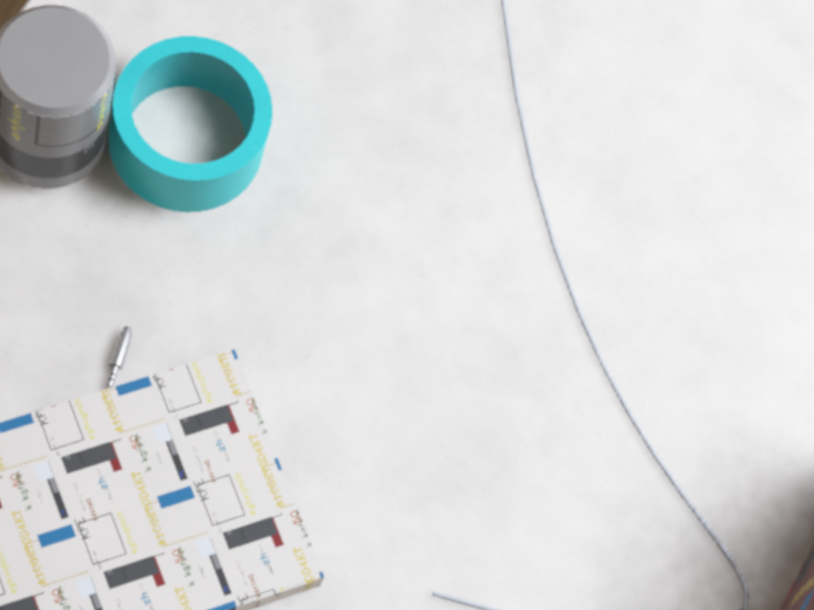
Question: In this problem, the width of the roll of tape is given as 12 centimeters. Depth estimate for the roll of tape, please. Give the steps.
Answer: Actual span ≈ 12.0 cm (from the question)
Edges: (112, 104), (265, 143)
Apparent span = √((265 - 112)² + (143 - 104)²) = 158 px
Focal length ≈ 2810 px
Depth = focal length · actual span / apparent span = 2810 · 12.0 / 158 = 213.4 cm
